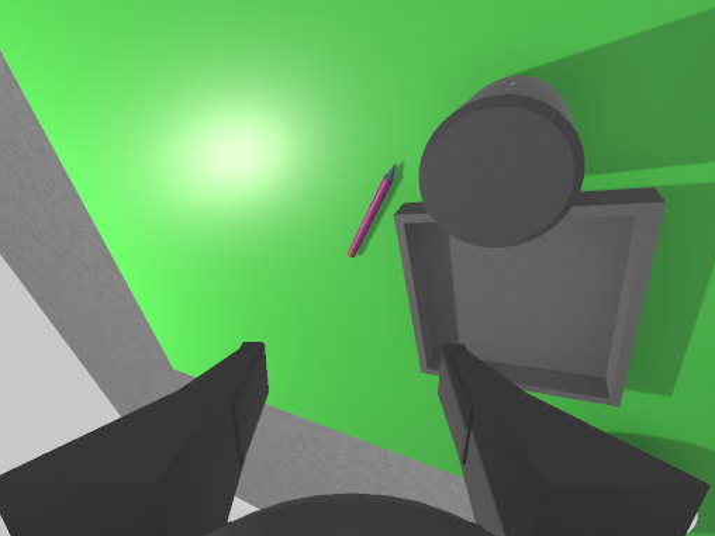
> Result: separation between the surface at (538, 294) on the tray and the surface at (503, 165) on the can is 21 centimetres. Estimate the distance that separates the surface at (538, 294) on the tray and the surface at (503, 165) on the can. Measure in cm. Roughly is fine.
21 centimetres
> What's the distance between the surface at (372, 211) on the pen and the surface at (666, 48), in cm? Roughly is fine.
25 centimetres
